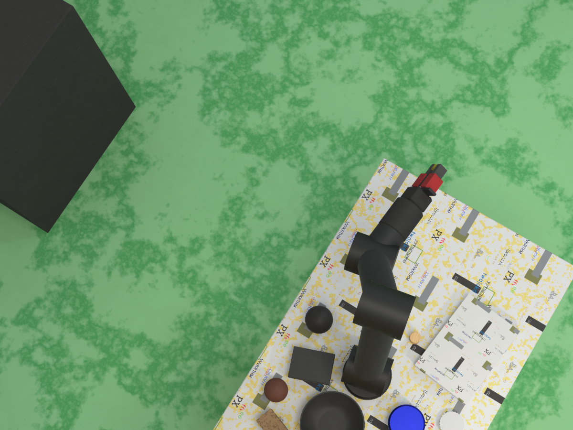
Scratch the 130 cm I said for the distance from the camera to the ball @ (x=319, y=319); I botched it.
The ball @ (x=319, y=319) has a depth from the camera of 220 cm.
